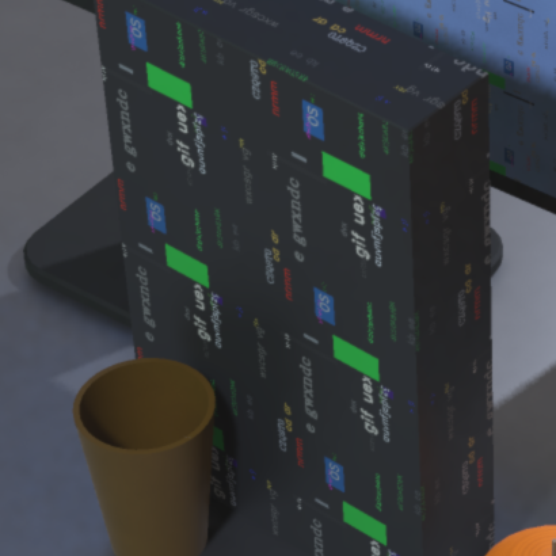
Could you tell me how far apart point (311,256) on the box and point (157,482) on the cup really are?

0.15 metres

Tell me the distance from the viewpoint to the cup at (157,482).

1.43 metres

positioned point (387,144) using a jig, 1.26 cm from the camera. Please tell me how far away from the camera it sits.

Roughly 1.26 metres. The 1.26 cm figure must have the wrong number or unit.

